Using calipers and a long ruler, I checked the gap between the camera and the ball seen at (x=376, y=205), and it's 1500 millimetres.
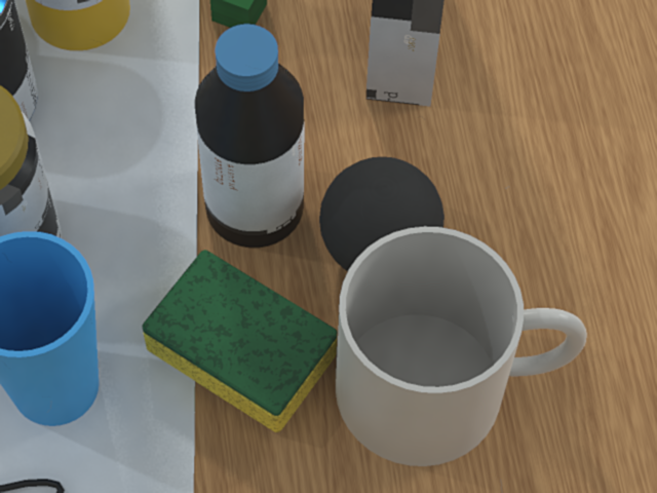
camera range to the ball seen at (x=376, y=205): 1500 millimetres
